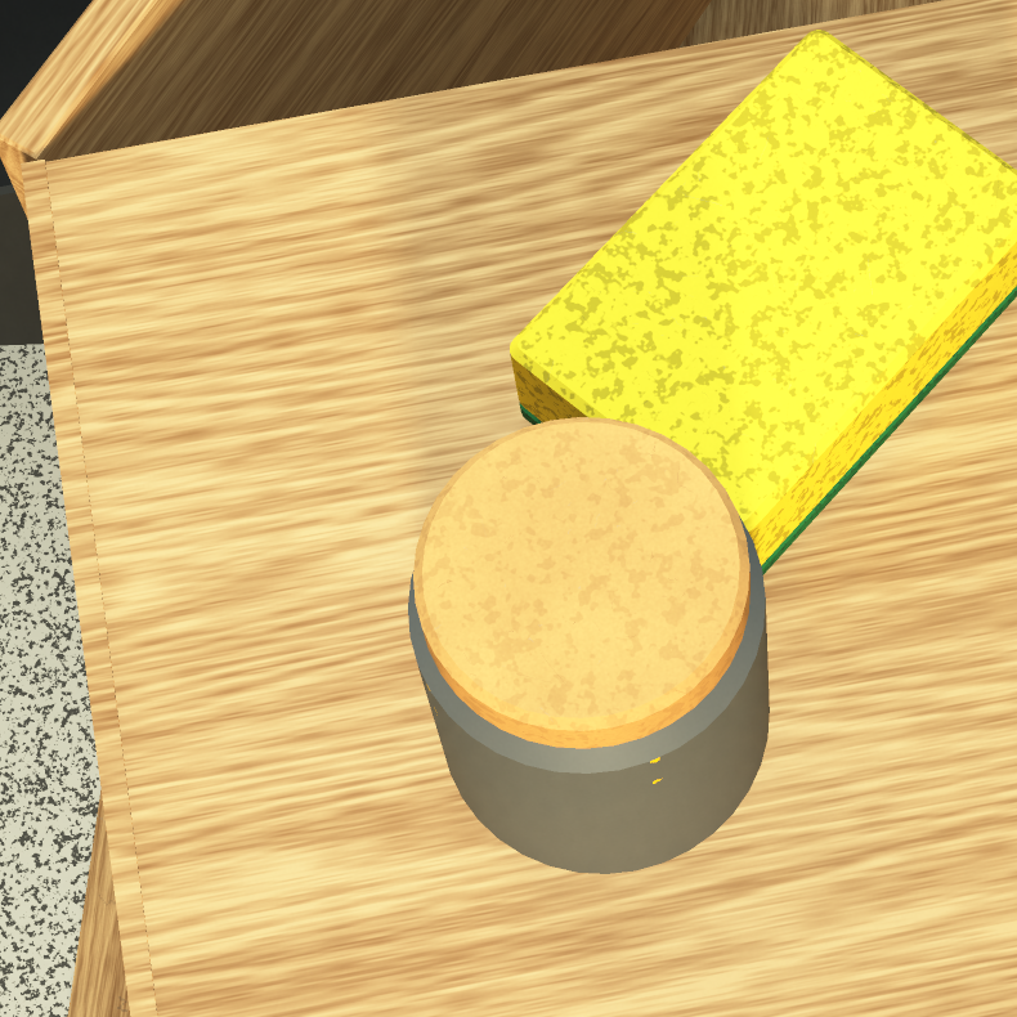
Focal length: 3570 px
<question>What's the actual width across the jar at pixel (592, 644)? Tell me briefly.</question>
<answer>Probably around 72 millimetres.</answer>
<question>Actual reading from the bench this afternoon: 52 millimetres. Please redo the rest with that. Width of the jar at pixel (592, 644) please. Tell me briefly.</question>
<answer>I'll go with the given 52 millimetres.</answer>
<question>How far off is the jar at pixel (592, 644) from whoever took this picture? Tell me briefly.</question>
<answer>It's 515 millimetres away.</answer>
